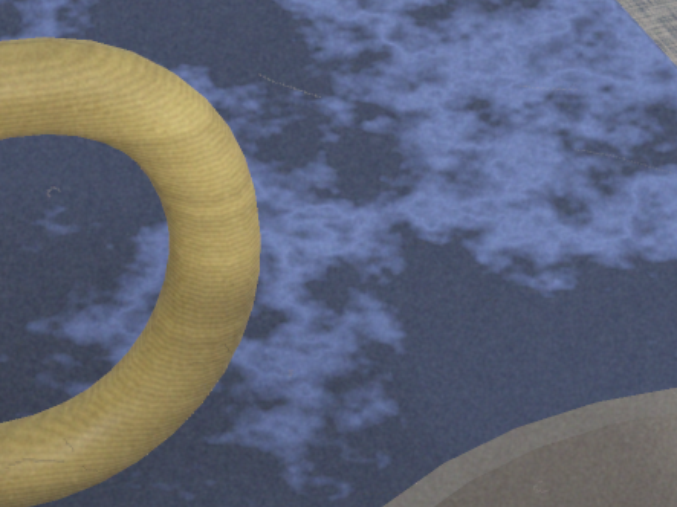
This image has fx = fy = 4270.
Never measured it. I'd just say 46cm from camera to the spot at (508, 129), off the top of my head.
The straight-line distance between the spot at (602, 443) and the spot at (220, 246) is 10cm.
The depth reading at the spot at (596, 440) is 36cm.
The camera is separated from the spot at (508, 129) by 56cm.
